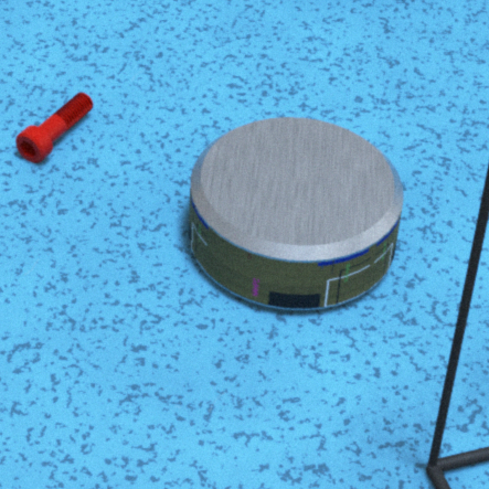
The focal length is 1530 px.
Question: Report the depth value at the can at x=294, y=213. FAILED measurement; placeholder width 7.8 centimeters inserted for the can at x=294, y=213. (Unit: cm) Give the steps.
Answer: Actual size ≈ 8.2 cm
Edges: (190, 197), (398, 230)
Size in pixels = √((398 − 190)² + (230 − 197)²) = 211 px
Depth = focal length × actual size ÷ size in pixels = 1530 × 8.2 ÷ 211 = 59.5 cm
